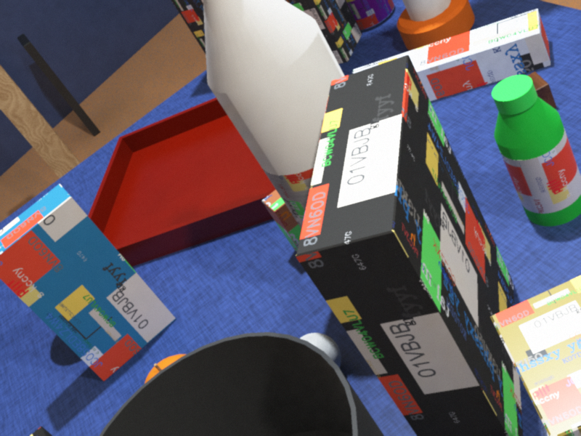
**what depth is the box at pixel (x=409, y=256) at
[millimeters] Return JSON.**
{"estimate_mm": 397}

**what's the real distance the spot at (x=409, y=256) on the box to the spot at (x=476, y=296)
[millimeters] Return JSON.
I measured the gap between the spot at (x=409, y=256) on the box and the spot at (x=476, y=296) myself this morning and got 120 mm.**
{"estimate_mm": 120}

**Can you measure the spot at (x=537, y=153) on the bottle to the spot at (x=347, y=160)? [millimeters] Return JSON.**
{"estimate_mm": 209}

